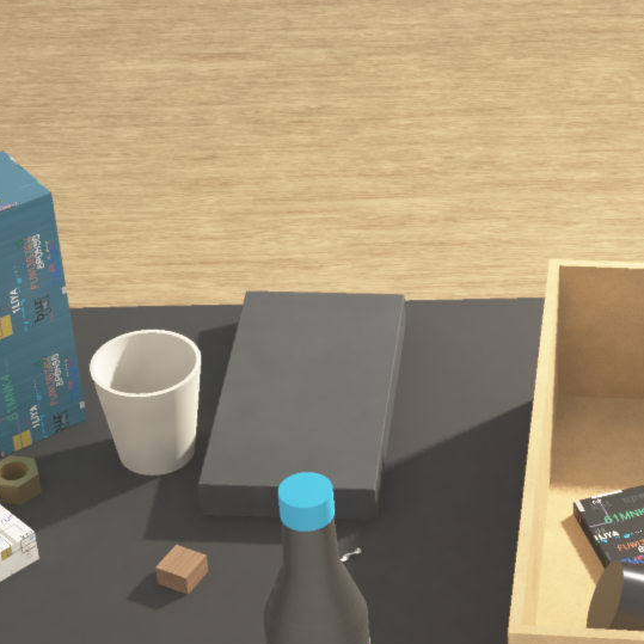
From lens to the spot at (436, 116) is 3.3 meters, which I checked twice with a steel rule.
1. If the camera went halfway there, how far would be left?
1.65 meters
